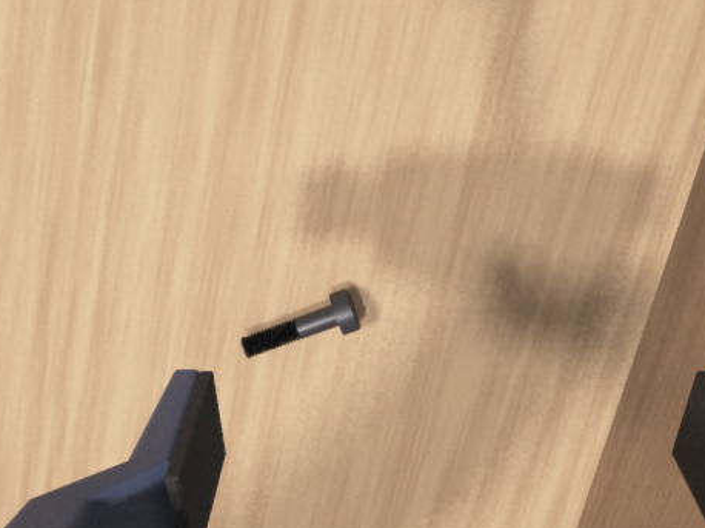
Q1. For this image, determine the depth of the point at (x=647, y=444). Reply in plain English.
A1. In camera coordinates, the point at (x=647, y=444) has a depth of 140.2 cm.

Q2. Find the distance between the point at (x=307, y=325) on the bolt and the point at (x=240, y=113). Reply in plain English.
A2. The distance from the point at (x=307, y=325) on the bolt to the point at (x=240, y=113) is 9.2 cm.

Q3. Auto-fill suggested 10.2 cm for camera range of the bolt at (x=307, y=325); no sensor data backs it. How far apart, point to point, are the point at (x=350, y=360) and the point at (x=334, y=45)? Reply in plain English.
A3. The 3D distance between the point at (x=350, y=360) and the point at (x=334, y=45) comes to 13.6 cm.

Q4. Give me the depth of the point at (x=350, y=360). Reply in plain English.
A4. The camera sees the point at (x=350, y=360) at a depth of 30.6 cm.

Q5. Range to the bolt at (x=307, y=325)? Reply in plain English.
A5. The camera is separated from the bolt at (x=307, y=325) by 28.6 cm.

